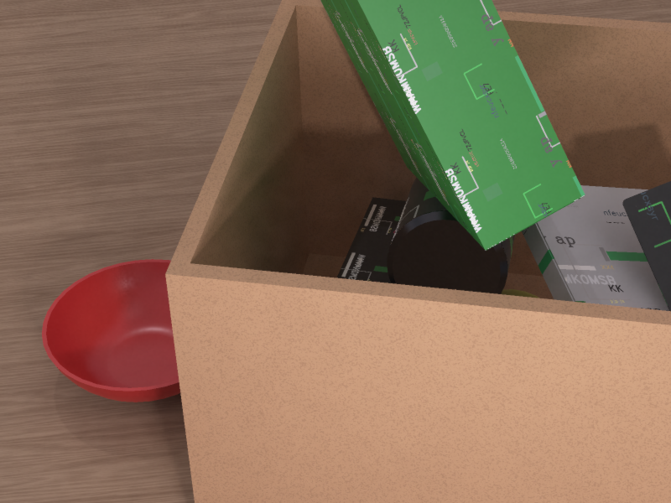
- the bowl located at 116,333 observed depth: 1138 millimeters
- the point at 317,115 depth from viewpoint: 1122 millimeters
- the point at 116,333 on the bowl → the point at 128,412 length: 78 millimeters
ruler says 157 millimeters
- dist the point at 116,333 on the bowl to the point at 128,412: 157 millimeters
